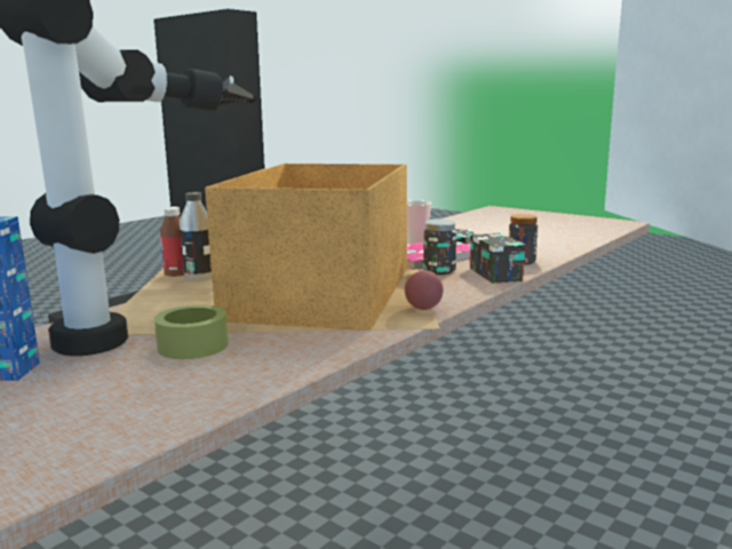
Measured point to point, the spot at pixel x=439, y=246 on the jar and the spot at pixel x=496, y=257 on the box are 120 mm apart.
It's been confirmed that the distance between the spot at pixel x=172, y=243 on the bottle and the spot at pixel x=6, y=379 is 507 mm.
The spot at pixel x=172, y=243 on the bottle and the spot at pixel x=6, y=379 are 507 mm apart.
